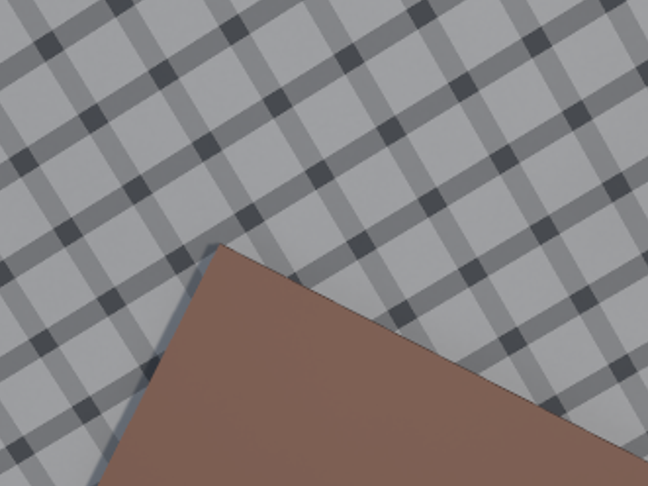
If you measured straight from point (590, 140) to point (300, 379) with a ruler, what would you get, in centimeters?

4.9 cm.

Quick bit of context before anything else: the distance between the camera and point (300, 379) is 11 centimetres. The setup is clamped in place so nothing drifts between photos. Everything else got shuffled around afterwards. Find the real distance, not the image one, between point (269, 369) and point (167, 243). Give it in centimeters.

2 cm.

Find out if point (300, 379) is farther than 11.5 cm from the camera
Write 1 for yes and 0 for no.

0

